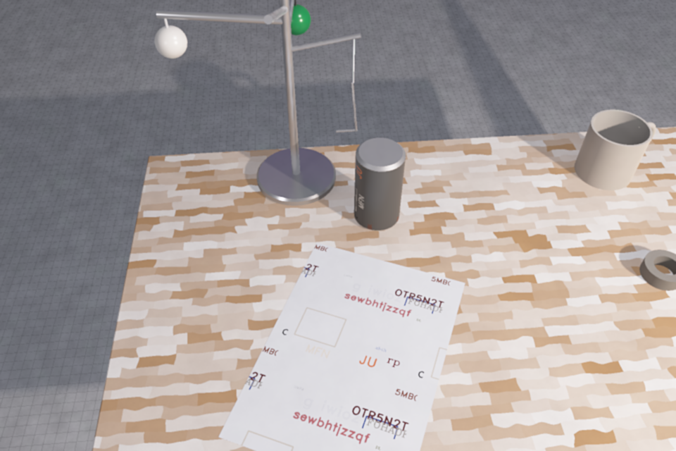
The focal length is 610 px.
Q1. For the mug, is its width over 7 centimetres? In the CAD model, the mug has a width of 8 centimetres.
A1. yes

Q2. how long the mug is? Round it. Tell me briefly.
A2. 12 centimetres end to end.

